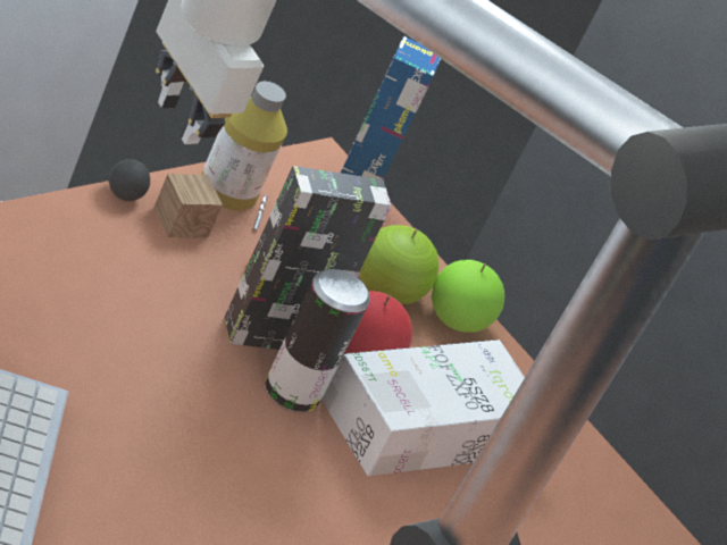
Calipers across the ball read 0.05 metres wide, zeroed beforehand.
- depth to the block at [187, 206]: 2.89 metres
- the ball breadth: 0.05 metres
